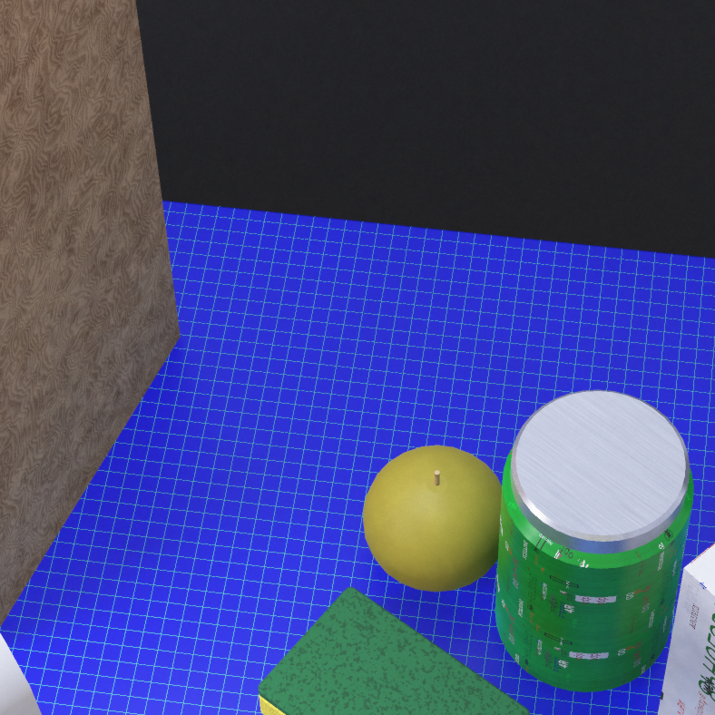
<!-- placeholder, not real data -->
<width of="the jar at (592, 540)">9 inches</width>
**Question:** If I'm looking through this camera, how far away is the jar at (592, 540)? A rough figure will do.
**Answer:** 44 inches

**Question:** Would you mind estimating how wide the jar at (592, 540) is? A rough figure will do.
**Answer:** 3 inches

